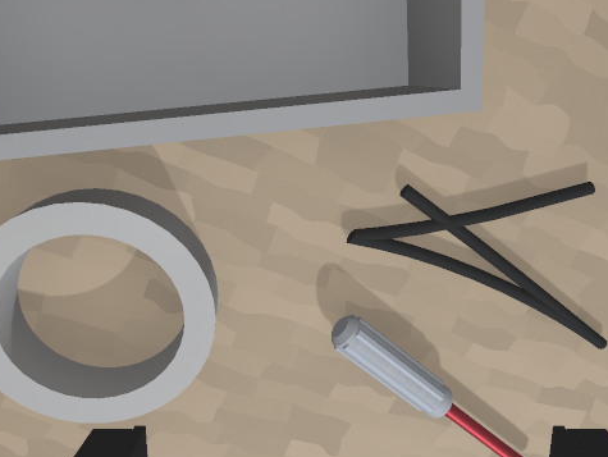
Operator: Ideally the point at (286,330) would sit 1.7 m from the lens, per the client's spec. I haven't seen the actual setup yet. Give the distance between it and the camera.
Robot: 0.245 m or so.
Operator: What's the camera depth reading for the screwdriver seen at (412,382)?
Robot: I'd estimate 0.242 m.
